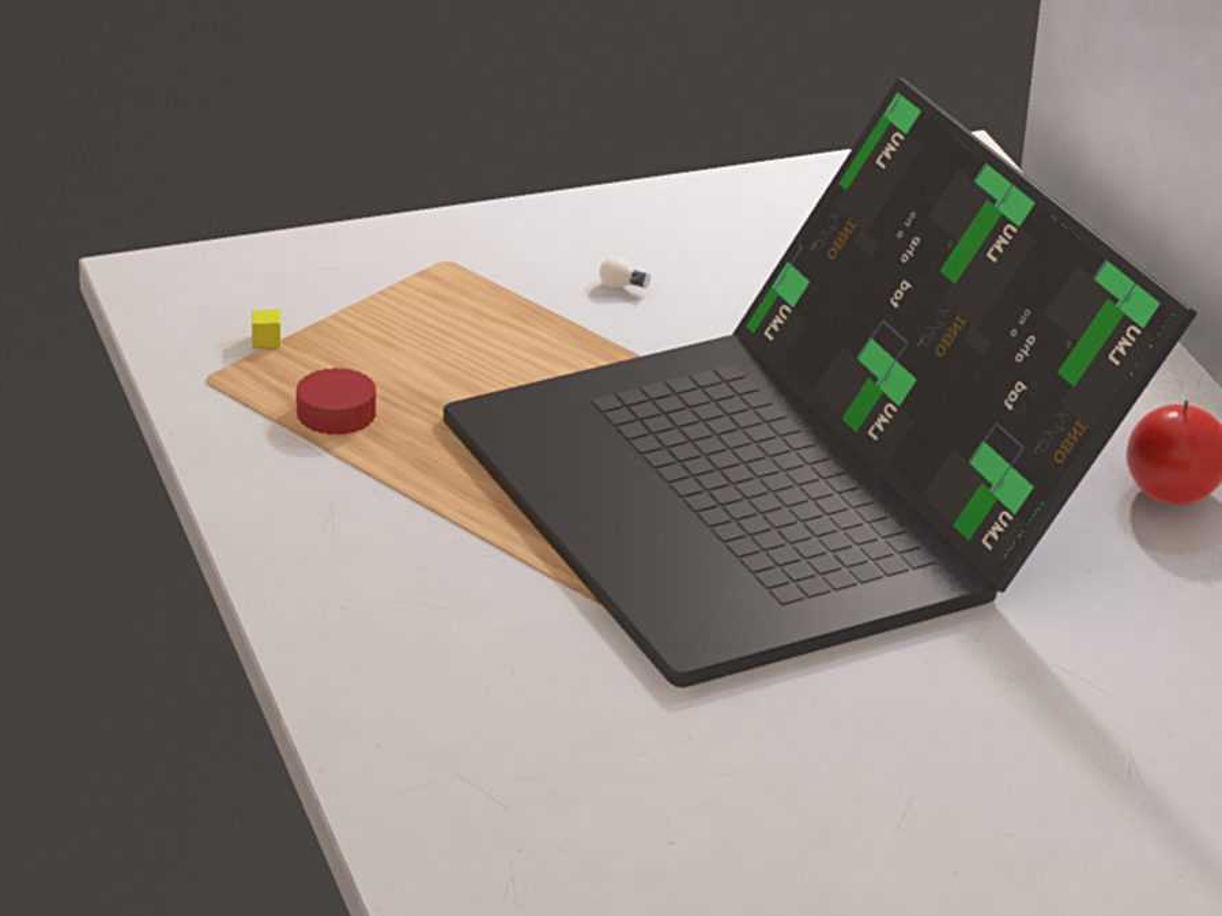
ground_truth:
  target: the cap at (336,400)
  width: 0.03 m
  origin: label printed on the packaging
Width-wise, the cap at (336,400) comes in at 0.03 m.
